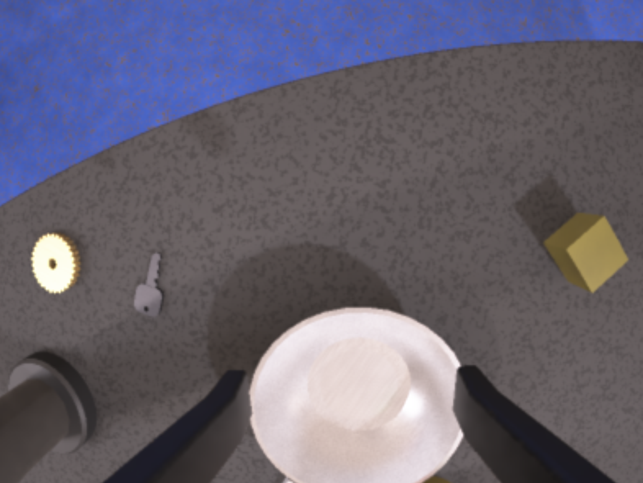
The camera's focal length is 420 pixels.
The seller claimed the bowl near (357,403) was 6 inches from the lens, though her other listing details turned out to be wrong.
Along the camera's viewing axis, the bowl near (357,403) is 11 inches out.
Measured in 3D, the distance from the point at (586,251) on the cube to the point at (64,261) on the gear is 14 inches.
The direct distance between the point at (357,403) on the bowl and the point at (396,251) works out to 4 inches.
